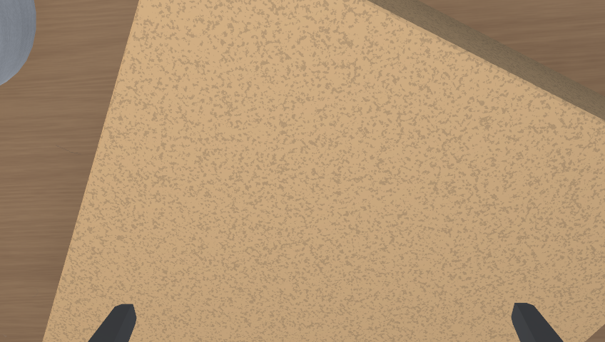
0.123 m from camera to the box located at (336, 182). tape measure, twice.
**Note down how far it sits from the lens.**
0.123 m

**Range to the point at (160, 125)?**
0.118 m

